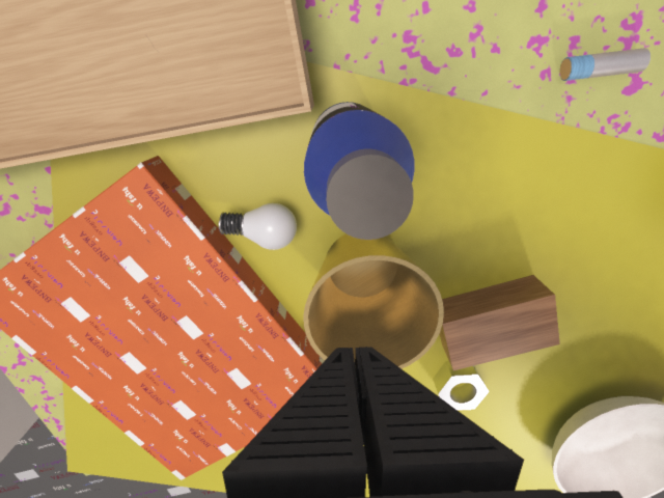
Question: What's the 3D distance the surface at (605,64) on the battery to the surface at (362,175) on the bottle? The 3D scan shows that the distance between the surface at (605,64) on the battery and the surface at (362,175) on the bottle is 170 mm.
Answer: 170 mm, as you mentioned.

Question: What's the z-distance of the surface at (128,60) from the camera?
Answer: Depth: 194 mm.

